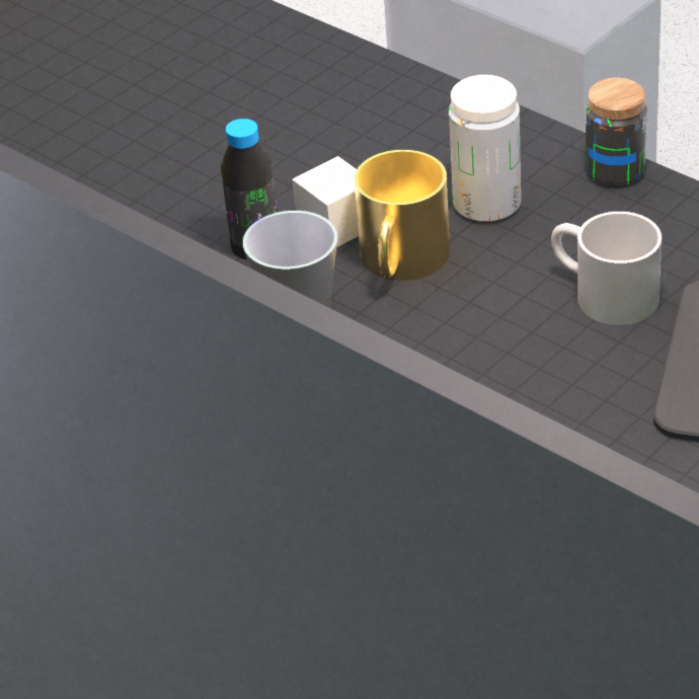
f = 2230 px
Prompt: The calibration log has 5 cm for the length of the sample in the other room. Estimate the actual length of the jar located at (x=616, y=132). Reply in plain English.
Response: The longest visible dimension of the jar located at (x=616, y=132) is 11 cm.

